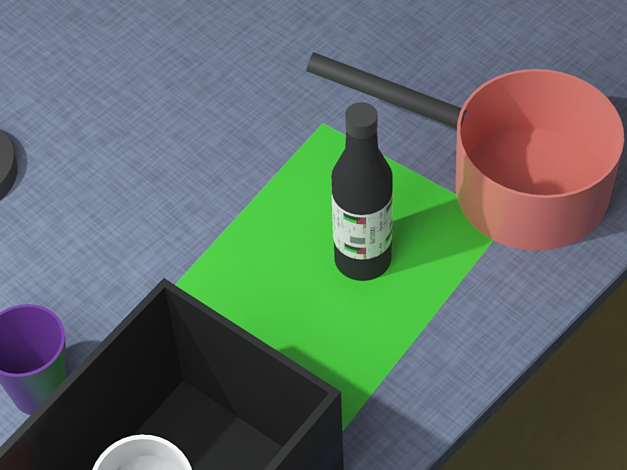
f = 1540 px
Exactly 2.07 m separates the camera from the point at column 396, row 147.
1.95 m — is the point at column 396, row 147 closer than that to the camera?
no
